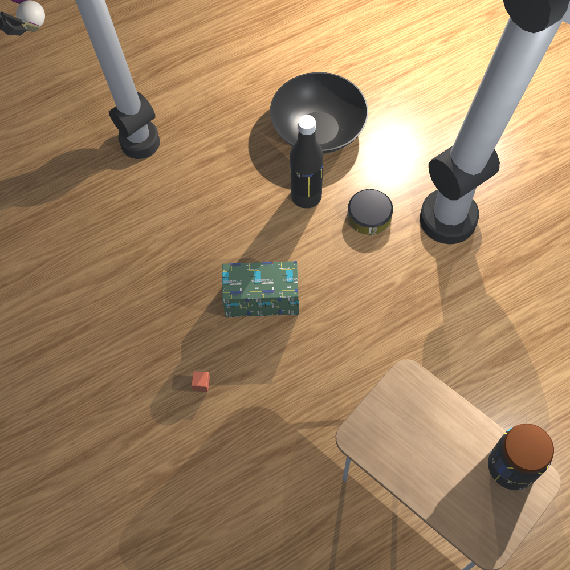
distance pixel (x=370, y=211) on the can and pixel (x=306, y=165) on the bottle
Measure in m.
0.16m
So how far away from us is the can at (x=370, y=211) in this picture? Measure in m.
1.58m
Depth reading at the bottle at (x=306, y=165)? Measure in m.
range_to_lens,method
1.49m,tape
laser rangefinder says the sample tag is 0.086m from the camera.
1.49m
